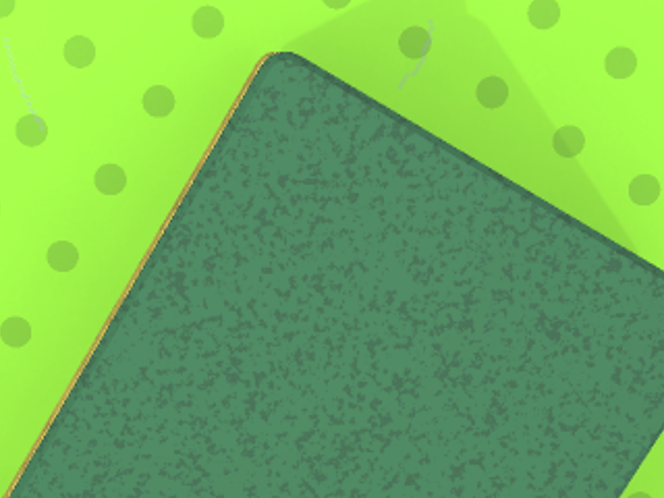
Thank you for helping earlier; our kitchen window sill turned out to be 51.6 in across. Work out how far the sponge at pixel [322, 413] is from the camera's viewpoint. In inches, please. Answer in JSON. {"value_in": 6.1}
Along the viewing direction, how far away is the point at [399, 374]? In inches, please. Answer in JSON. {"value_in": 6.1}
